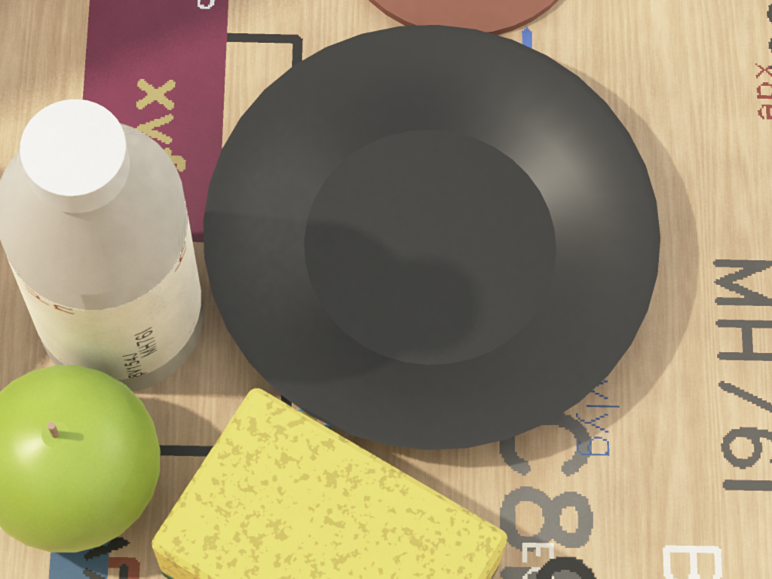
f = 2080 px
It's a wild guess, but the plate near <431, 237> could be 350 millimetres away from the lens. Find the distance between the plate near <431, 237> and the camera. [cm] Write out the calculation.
Actual size ≈ 15.8 cm
Edge pixels: (203, 237), (660, 237)
Apparent size = 660 - 203 = 457 px
Distance from the camera = focal length * actual size / apparent size = 2080 * 15.8 / 457 = 71.9 cm
